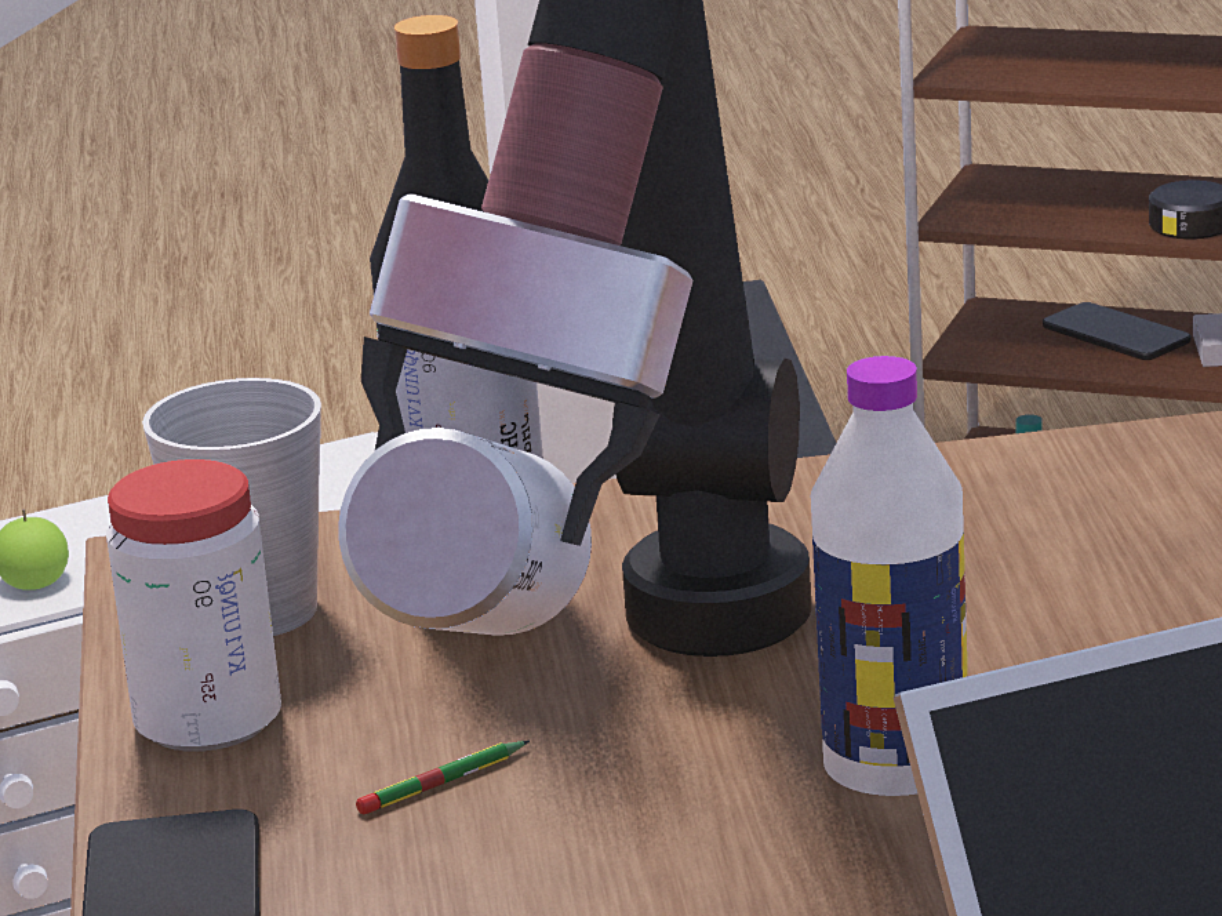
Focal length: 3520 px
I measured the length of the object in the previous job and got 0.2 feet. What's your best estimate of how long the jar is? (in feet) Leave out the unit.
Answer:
0.4
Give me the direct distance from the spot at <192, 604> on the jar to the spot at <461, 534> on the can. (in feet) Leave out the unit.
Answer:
1.2
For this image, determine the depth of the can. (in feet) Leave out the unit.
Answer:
4.2
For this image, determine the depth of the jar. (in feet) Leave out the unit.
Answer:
5.3
